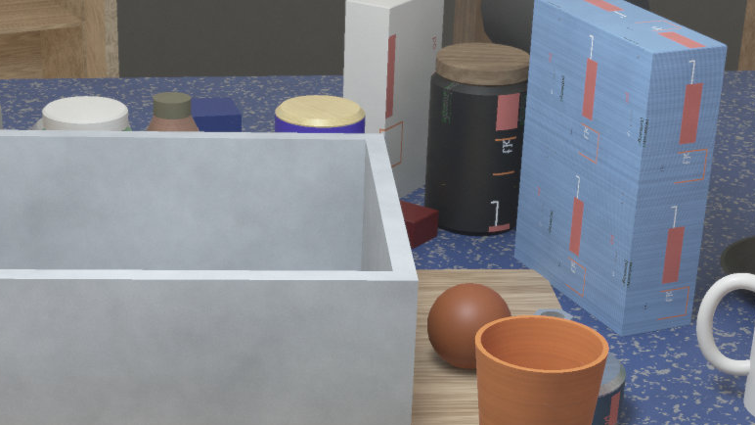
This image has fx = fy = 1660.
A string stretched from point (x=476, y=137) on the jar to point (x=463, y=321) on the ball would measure 26.2 cm.
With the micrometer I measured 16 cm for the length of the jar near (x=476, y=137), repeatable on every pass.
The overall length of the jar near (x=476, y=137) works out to 16 cm.
